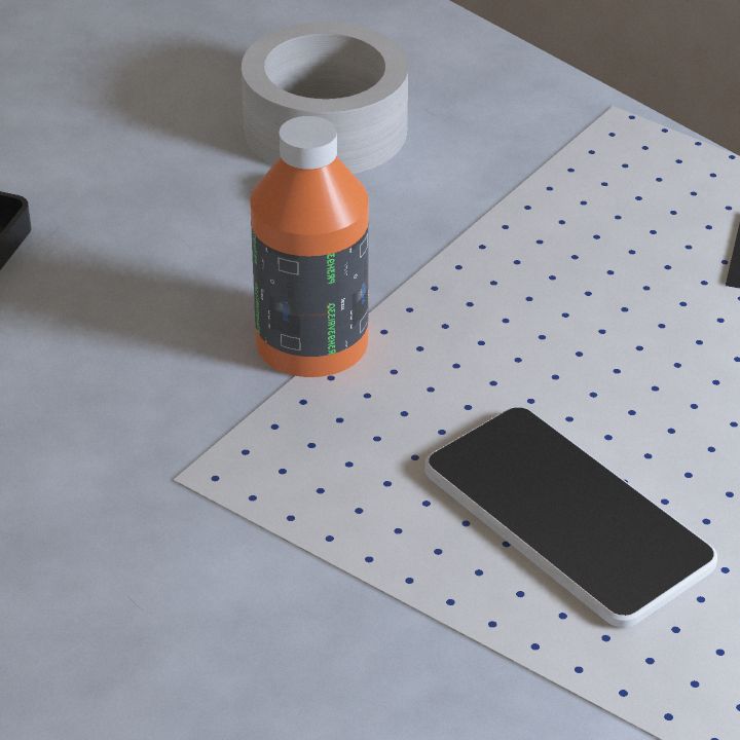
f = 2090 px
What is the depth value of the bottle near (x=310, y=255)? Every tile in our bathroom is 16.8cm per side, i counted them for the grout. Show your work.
Real size: about 6.2 cm
Endpoints: (252, 246), (368, 246)
Size in the image = 368 - 252 = 116 px
Depth = focal length * real size / size in the image = 2090 * 6.2 / 116 = 111.7 cm
